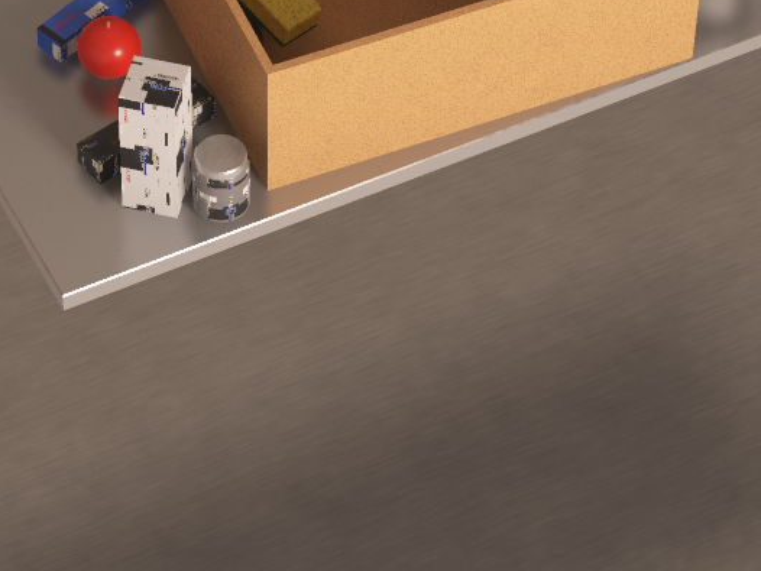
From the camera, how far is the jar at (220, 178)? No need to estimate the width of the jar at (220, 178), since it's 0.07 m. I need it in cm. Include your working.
Actual size = 7.0 cm (as stated)
Edge pixels: (193, 178), (249, 178)
Apparent size = 249 − 193 = 56 px
Focal length ≈ 4130 px
Distance = focal length × actual size / apparent size = 4130 × 7.0 / 56 = 516.2 cm
